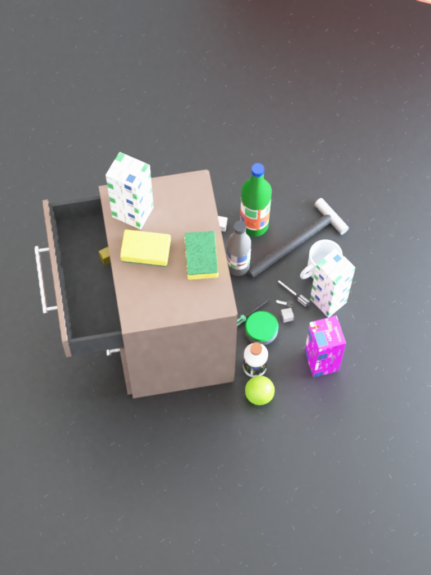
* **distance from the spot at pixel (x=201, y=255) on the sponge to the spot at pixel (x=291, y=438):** 0.59 meters
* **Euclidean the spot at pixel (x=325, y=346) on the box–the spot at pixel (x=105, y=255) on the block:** 0.57 meters
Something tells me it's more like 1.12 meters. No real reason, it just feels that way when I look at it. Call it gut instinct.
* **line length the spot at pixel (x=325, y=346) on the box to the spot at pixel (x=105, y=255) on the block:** 0.57 meters
